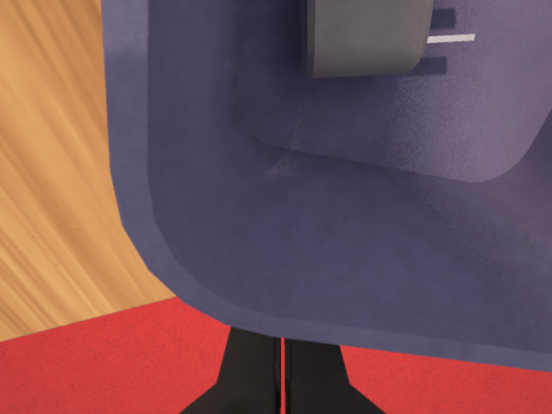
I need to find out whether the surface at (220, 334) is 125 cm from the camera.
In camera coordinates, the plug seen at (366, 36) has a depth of 7 cm.
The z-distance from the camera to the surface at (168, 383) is 133 cm.
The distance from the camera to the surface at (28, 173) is 12 cm.
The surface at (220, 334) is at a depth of 119 cm.
